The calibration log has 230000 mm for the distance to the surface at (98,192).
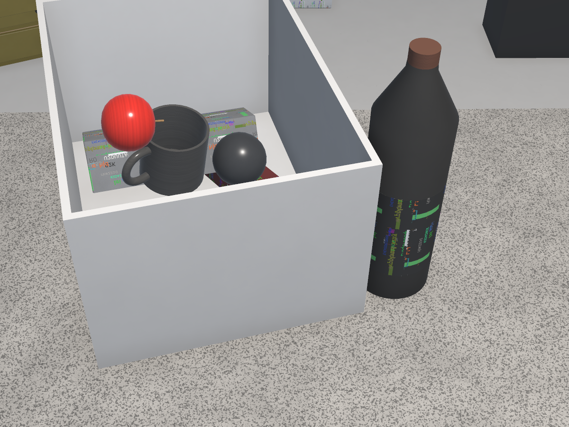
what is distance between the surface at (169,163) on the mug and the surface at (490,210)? 421 mm.
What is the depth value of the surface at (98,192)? Roughly 1066 mm. The 230000 mm figure must have the wrong number or unit.
